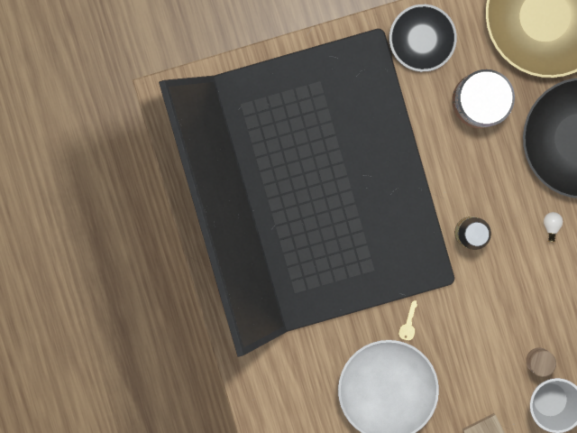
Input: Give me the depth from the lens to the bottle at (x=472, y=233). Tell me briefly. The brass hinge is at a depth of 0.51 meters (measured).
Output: Around 2.93 meters.
